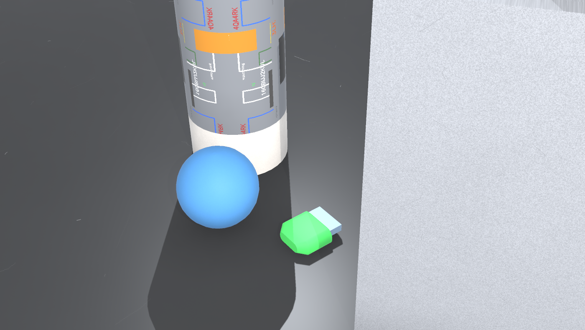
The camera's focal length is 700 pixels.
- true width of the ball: 5.5 cm.
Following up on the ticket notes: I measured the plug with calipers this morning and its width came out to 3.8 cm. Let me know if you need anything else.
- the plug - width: 3.8 cm.
